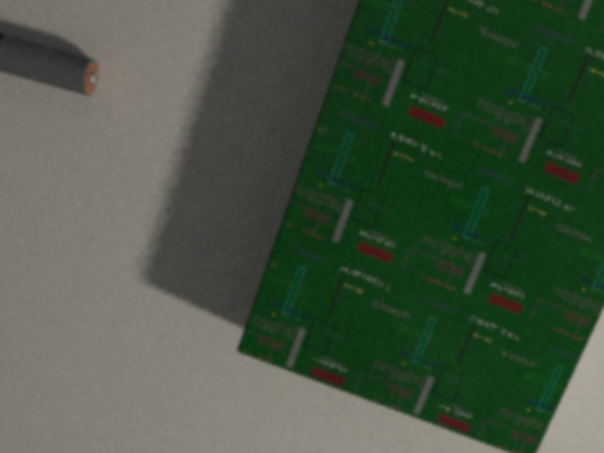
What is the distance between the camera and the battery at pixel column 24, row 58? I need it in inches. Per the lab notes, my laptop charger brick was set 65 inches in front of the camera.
14.5
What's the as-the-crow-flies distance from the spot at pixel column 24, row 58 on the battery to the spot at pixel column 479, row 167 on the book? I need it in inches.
7
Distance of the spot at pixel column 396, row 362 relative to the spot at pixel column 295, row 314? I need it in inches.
1.7
